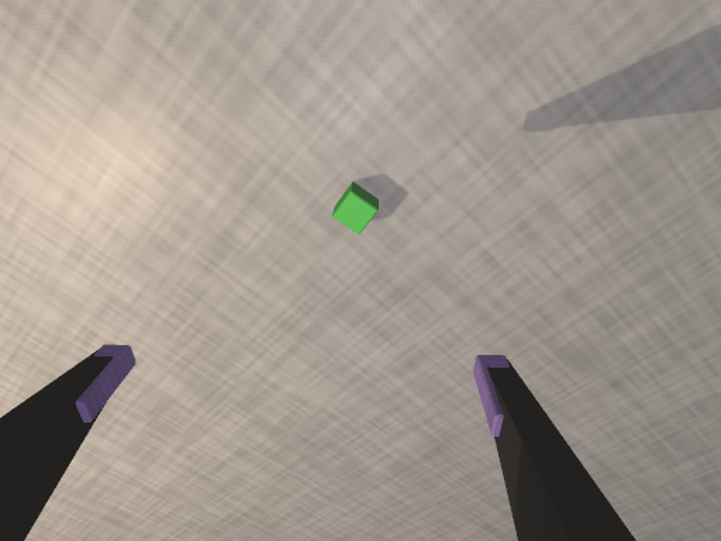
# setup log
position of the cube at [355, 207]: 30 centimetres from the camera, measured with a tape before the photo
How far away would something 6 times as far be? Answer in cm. Going by the figure you gave, it's 180 centimeters.
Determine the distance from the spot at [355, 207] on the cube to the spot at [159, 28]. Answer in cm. The segment joining the spot at [355, 207] on the cube and the spot at [159, 28] has a length of 17.5 centimeters.
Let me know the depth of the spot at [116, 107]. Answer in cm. The z-distance from the camera to the spot at [116, 107] is 29.6 centimeters.
